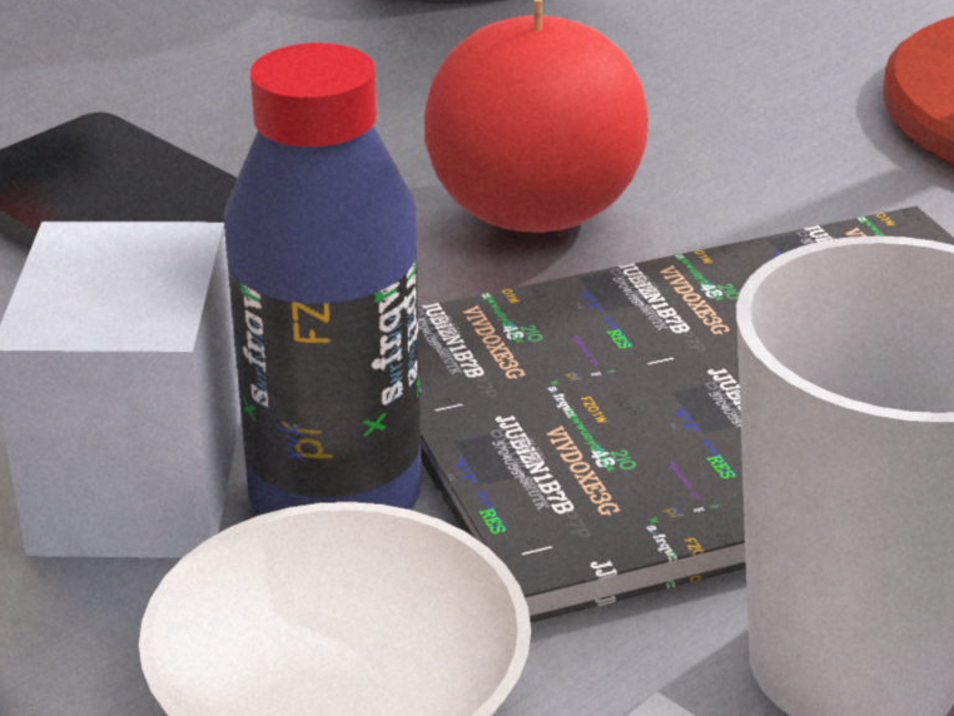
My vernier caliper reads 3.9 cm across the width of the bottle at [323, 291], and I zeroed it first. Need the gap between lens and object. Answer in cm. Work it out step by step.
True size ≈ 3.9 cm (as stated)
Opposite edges: (229, 280), (416, 274)
Size in the image = √((416 − 229)² + (280 − 274)²) = 187 px
Focal length ≈ 1840 px
Distance from the camera = focal length × true size / size in the image = 1840 × 3.9 / 187 = 38.4 cm
